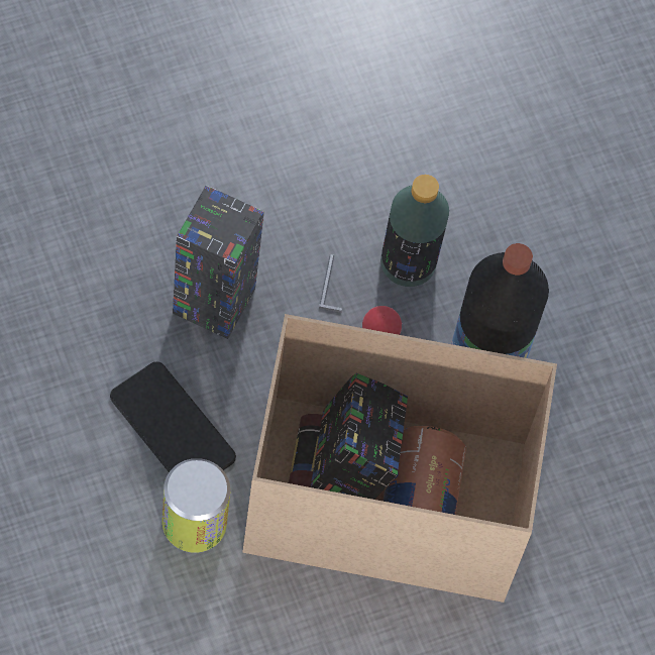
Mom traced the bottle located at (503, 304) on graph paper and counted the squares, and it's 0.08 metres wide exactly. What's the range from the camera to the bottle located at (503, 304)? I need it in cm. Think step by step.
Real span ≈ 8.0 cm (your figure)
Edges: (466, 288), (543, 310)
Span in pixels = √((543 - 466)² + (310 - 288)²) = 80 px
Focal length ≈ 2710 px
Distance from the camera = focal length × real span / span in pixels = 2710 × 8.0 / 80 = 271.0 cm
